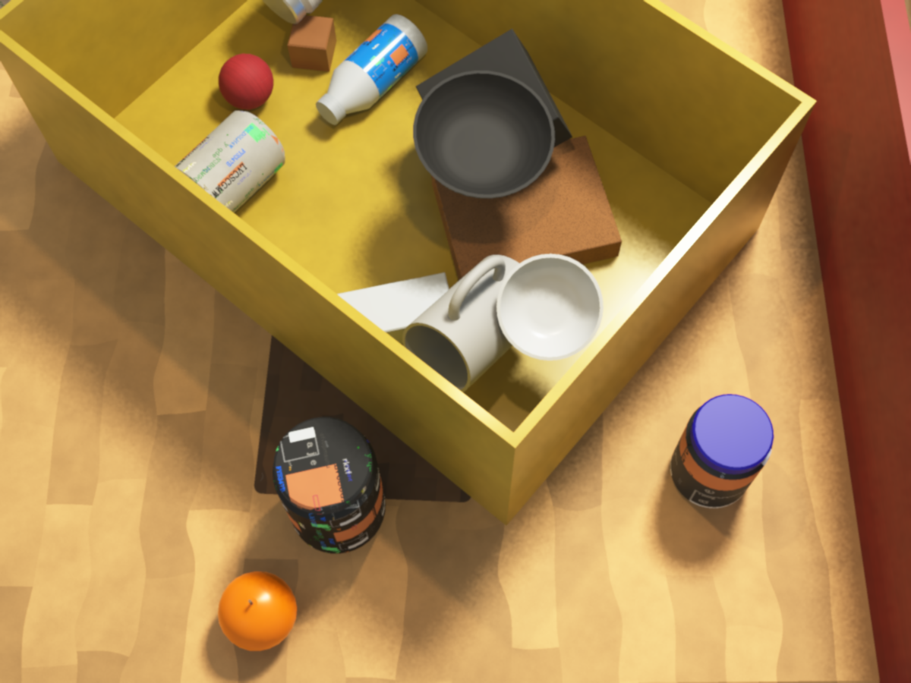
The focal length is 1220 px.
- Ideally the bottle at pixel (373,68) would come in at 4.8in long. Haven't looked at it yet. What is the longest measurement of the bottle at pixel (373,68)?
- It comes to about 5.3in.
